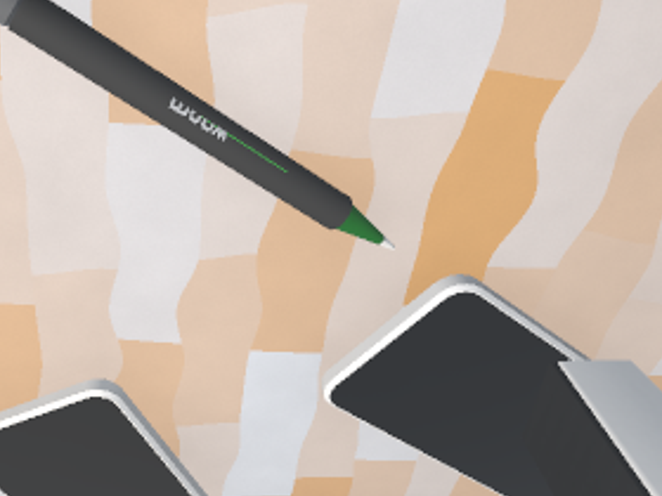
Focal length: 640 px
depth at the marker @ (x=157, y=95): 154 millimetres
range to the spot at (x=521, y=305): 241 millimetres
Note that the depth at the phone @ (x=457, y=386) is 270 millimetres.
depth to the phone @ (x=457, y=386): 270 millimetres
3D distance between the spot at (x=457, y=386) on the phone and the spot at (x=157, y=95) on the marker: 169 millimetres
